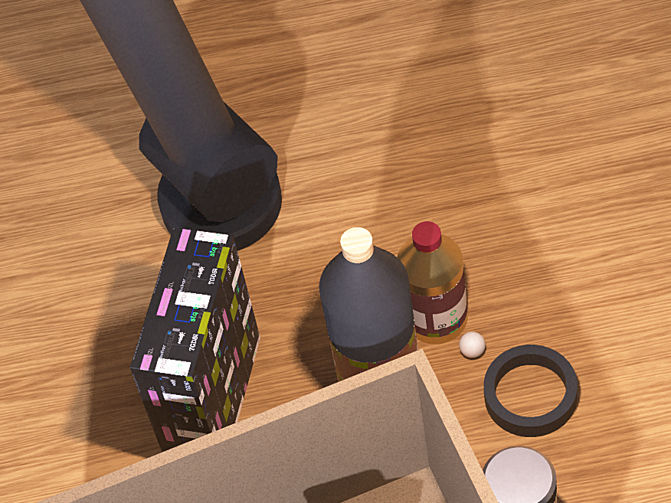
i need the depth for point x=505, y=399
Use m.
2.17 m
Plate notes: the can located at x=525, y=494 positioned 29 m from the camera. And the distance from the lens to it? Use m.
Roughly 1.98 m. The 29 m figure must have the wrong number or unit.
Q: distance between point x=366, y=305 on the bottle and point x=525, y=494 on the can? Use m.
0.24 m
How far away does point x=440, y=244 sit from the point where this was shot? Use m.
2.1 m
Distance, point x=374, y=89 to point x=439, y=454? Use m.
0.55 m
